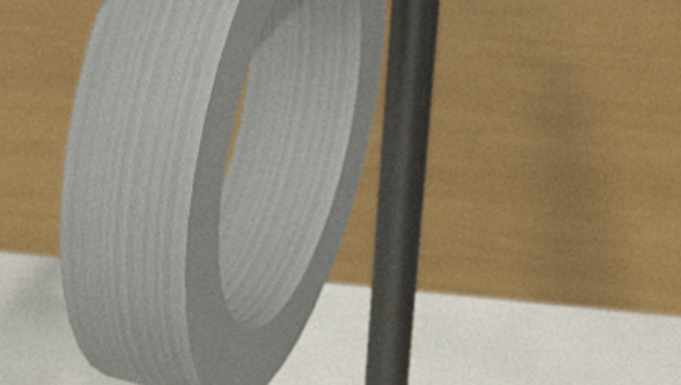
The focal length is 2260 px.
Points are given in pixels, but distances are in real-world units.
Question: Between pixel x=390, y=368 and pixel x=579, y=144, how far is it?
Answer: About 216.6 cm.

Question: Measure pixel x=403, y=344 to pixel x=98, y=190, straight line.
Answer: Estimated: 15.7 cm.

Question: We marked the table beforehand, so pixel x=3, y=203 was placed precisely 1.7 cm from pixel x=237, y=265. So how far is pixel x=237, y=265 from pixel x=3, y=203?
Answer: About 206.5 cm, going by the photo. Is 1.7 cm a typo?

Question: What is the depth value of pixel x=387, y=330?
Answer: It's roughly 52.8 cm from the lens.

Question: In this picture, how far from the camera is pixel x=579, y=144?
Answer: Approximately 268.1 cm.

